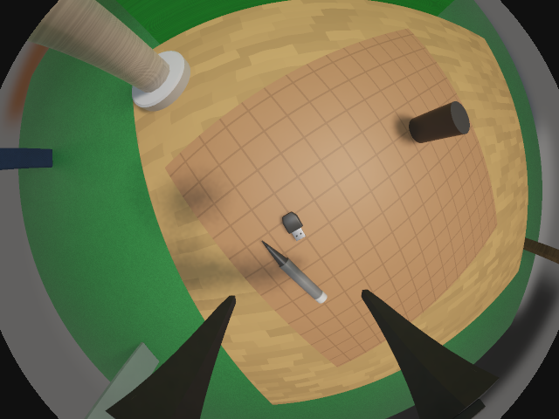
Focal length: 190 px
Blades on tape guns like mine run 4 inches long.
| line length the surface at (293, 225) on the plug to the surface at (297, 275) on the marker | 2 inches |
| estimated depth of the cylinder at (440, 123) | 5 inches |
